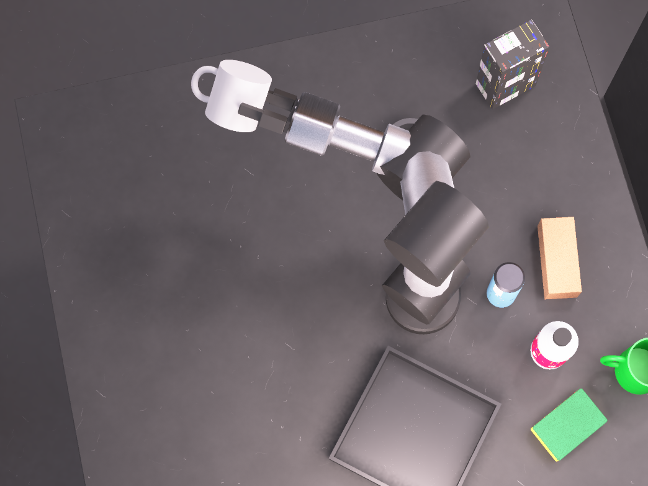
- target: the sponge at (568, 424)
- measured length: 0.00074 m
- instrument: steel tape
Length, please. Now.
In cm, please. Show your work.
0.00074 m can't be right, so I'll go by the picture.
Depth ≈ 189.1 cm
Edge pixels: (543, 445), (594, 404)
Size in pixels = √((594 − 543)² + (445 − 404)²) = 65 px
Focal length ≈ 1100 px
Actual size = depth × size in pixels / focal length = 189.1 × 65 / 1100 = 11.2 cm
